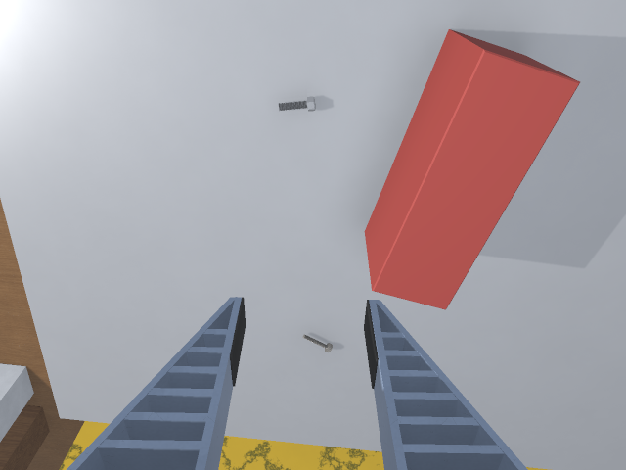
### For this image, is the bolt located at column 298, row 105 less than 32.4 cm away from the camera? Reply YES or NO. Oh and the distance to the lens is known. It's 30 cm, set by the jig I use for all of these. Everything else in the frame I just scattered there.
YES

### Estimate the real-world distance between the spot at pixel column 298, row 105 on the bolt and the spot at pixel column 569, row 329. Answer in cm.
roughly 30.8 cm

